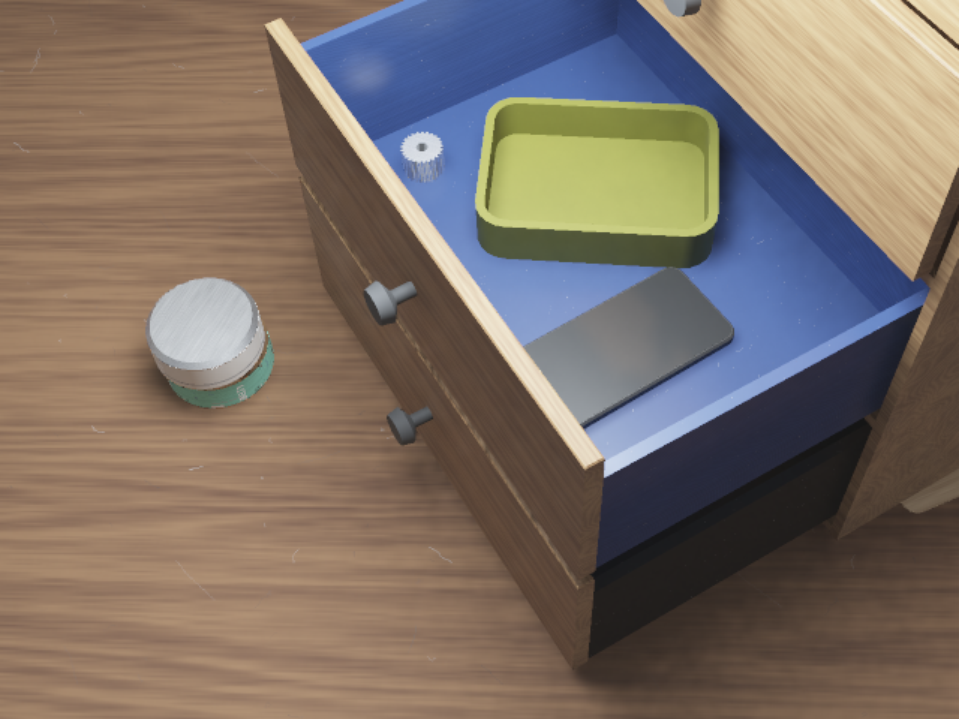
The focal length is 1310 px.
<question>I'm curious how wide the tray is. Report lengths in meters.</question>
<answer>Probably around 0.161 metres.</answer>
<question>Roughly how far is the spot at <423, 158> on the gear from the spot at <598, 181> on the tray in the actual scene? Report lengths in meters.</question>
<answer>Straight line: 0.124 metres.</answer>
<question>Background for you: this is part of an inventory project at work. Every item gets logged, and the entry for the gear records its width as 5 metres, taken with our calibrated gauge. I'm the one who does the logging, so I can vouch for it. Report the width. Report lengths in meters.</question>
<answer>5 metres can't be right. It looks like about 0.028 metres.</answer>
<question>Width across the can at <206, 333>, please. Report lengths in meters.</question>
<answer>0.082 metres or so.</answer>
